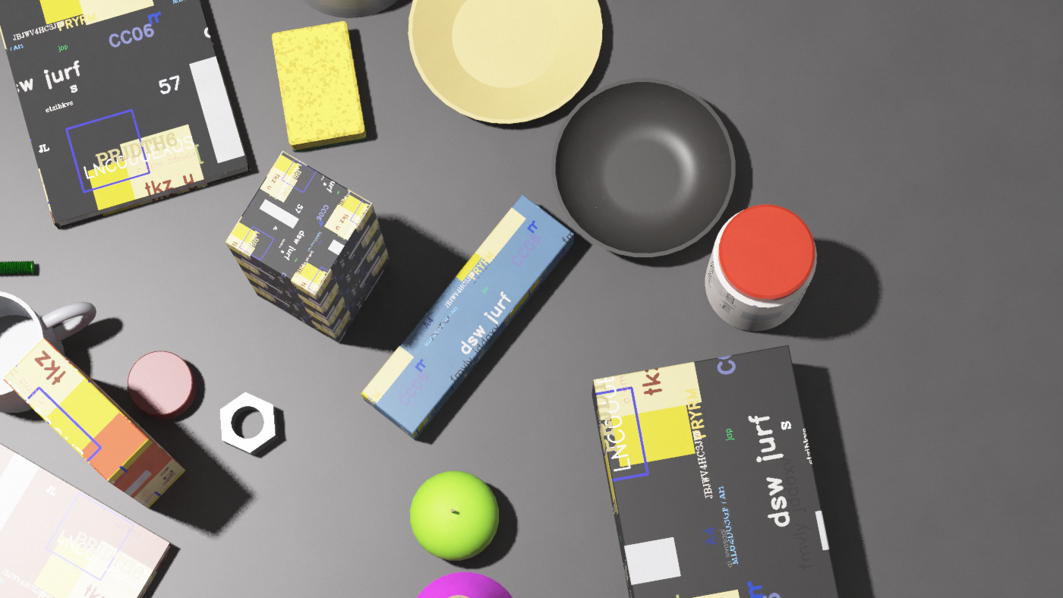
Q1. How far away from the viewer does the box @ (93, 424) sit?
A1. 1.77 metres.

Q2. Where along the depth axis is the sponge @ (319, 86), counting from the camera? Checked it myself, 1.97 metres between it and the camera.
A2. 1.97 metres.

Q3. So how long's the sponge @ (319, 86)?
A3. 0.09 metres.

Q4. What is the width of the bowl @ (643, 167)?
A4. 0.13 metres.

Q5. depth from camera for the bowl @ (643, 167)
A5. 1.98 metres.

